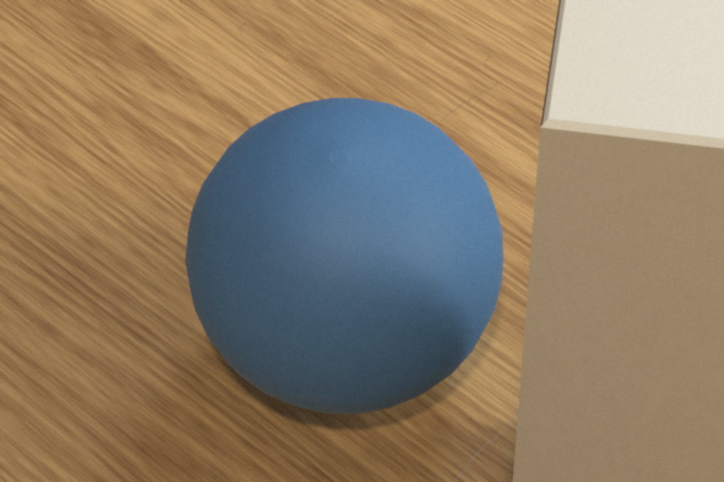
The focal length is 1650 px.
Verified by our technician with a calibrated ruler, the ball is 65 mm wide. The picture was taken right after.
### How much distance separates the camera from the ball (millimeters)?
~316 mm

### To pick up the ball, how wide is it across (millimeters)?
65 mm

